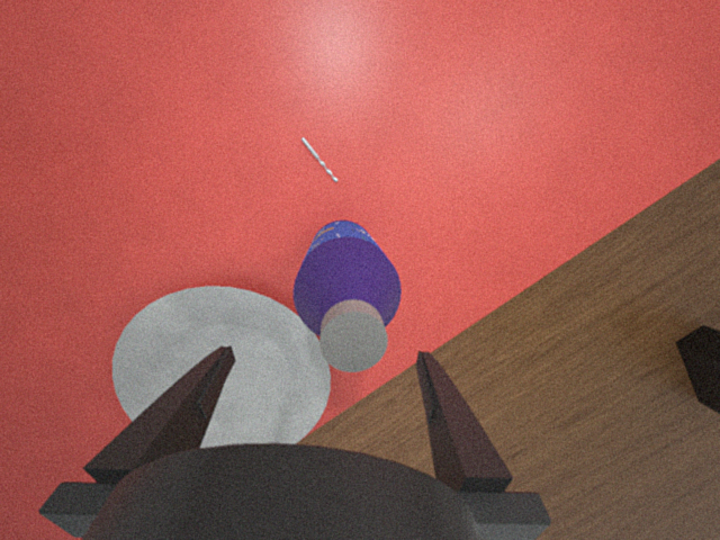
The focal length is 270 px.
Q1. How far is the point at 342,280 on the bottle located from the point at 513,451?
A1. ~74 inches

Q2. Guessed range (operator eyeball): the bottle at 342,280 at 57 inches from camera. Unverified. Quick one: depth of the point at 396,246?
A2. ~12 inches

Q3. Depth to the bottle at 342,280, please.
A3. ~6 inches

